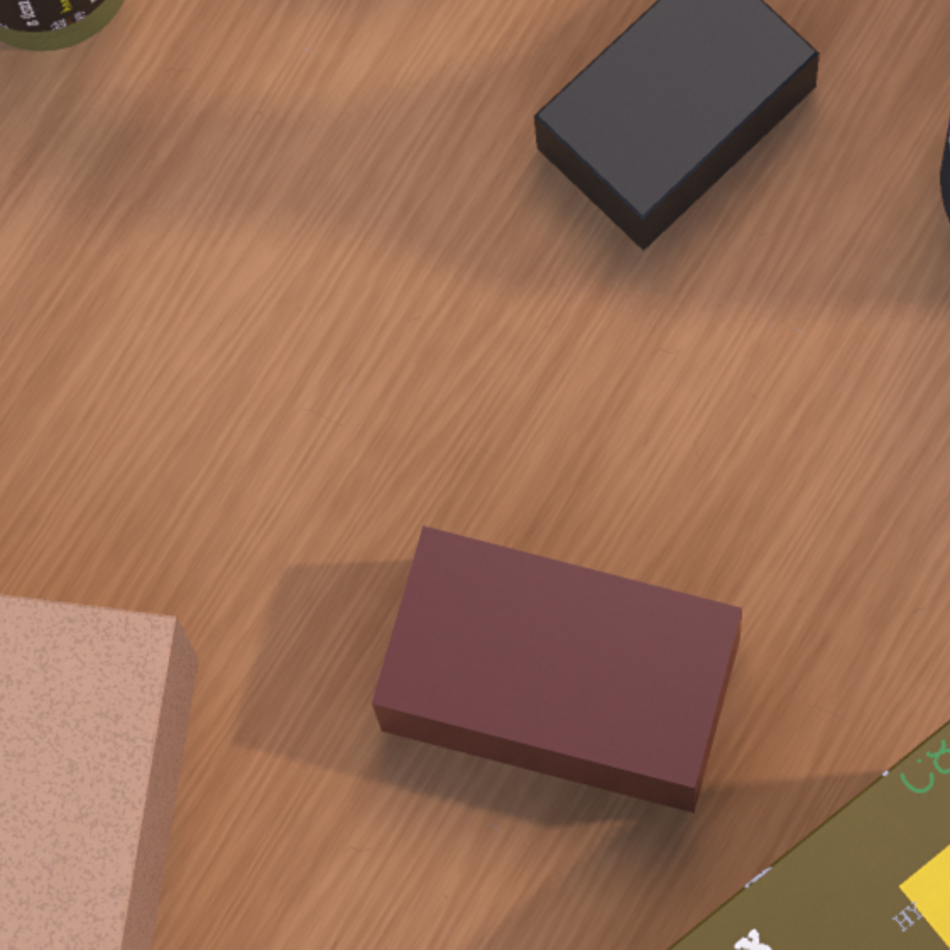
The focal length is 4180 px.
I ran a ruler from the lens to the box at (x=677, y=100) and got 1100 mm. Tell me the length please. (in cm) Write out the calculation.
Distance ≈ 110.0 cm (as stated)
Endpoints: (581, 190), (771, 9)
Size in pixels = √((771 − 581)² + (190 − 9)²) = 262 px
Physical size = distance × size in pixels / focal length = 110.0 × 262 / 4180 = 6.9 cm
